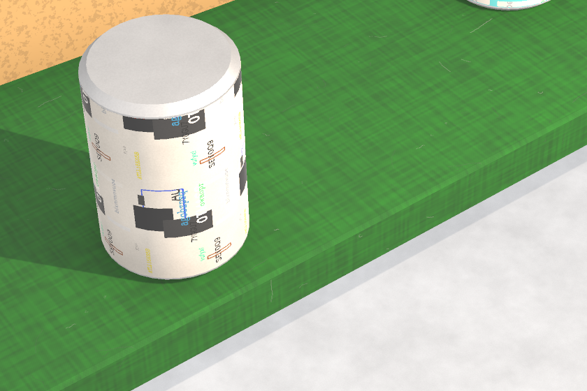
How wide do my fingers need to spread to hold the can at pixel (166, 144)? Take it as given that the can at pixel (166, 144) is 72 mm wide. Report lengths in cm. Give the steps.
Actual size ≈ 7.2 cm (given)
Answer: 7.2 cm
